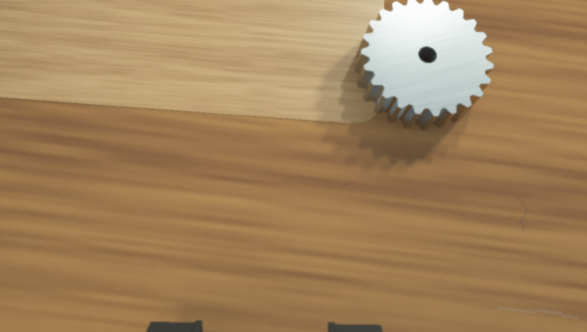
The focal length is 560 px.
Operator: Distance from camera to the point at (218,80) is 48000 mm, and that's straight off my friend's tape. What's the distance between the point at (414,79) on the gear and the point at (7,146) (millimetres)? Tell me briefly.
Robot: Close to 126 mm.
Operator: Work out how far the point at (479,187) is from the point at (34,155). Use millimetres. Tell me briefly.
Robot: approx 137 mm
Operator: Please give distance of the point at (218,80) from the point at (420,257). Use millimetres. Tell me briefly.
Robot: 84 mm or so.
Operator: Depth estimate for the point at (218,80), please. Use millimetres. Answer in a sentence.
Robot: I think there's been a mix-up: it looks like 181 mm, not 48000 mm.
